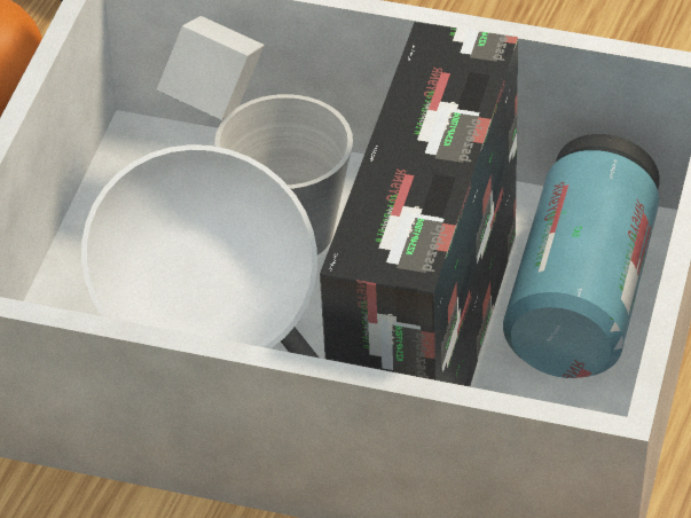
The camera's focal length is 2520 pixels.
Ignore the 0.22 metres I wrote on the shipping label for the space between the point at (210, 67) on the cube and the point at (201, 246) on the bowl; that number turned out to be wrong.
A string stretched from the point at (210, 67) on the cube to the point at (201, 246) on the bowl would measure 0.11 metres.
